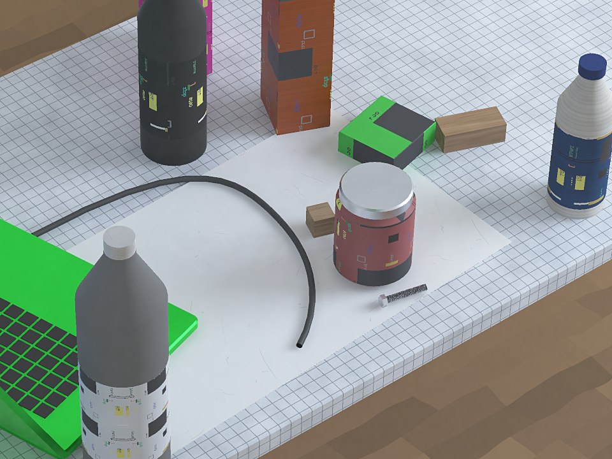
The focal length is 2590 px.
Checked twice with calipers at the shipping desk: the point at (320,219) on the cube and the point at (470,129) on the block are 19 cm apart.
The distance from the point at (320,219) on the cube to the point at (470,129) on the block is 19 cm.
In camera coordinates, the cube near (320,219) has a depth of 233 cm.
